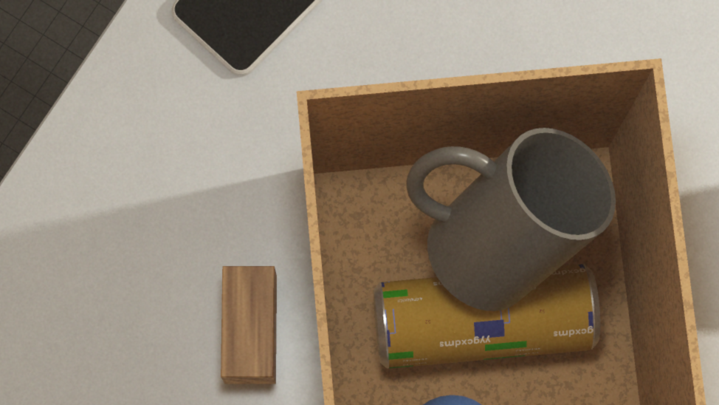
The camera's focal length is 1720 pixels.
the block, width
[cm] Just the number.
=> 3.3
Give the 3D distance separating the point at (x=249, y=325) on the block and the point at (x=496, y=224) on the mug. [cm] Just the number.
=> 18.2
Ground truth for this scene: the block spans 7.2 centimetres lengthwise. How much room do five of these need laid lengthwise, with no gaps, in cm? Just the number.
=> 36
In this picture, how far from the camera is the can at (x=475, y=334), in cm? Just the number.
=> 102.9
